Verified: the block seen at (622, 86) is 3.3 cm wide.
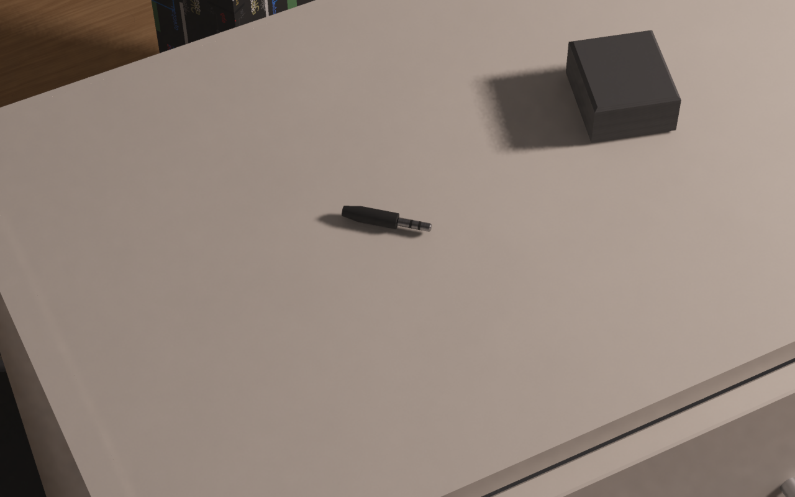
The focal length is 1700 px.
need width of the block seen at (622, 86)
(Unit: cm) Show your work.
Real span ~ 3.3 cm (from the question)
No estimate is needed, so the answer is 3.3 cm.
